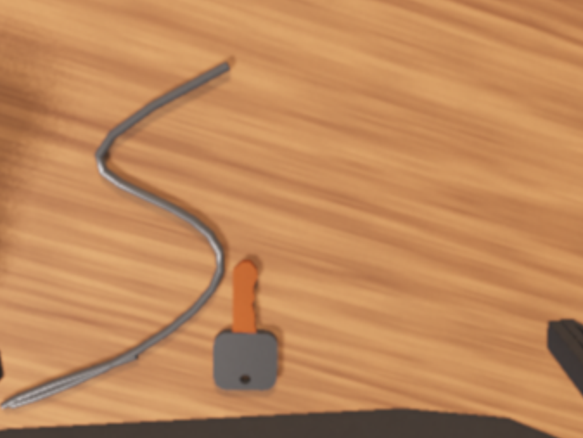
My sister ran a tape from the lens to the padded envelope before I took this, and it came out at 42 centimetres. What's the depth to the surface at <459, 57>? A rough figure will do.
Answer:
It's about 21 centimetres away.
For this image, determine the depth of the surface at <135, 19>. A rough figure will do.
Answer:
Its depth is about 20 centimetres.
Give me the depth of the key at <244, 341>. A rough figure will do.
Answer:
About 24 centimetres from the camera.
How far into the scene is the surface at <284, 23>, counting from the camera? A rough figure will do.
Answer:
Somewhere near 20 centimetres.
